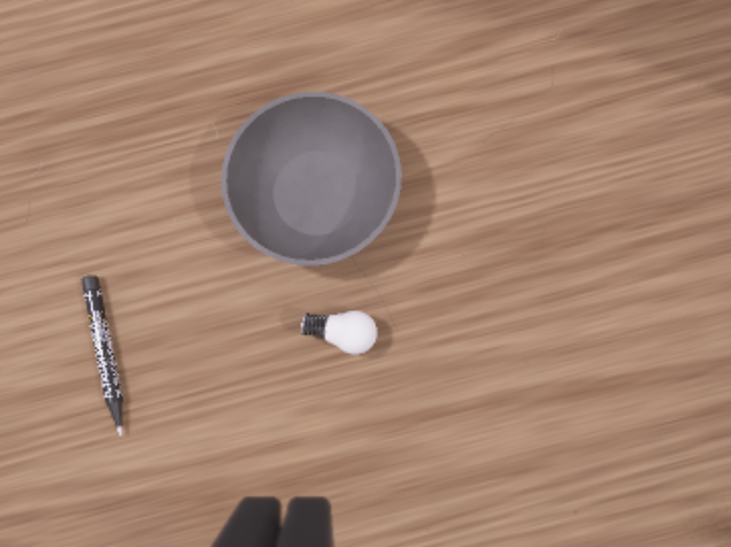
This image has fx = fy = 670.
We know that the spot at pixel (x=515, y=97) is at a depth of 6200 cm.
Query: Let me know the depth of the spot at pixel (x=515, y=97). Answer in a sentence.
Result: Roughly 40.7 cm. The 6200 cm figure must have the wrong number or unit.
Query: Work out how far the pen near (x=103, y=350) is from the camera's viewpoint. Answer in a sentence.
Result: The depth is 38.1 cm.
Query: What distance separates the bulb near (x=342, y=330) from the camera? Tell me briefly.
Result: Roughly 36.3 cm.
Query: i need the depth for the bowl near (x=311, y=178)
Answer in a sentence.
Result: It's 39.9 cm away.
